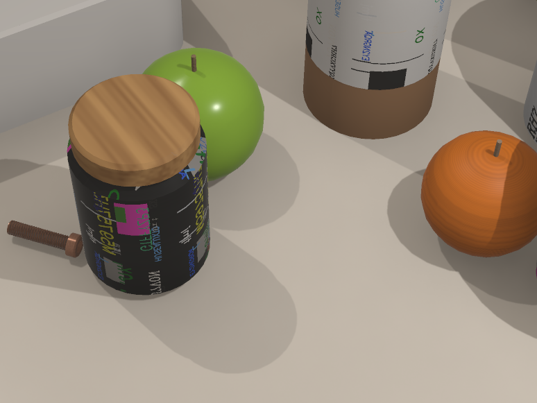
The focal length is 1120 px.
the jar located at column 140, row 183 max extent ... 11 cm
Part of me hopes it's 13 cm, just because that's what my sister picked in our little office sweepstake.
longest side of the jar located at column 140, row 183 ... 11 cm
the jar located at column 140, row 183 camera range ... 50 cm
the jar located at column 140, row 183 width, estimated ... 6 cm
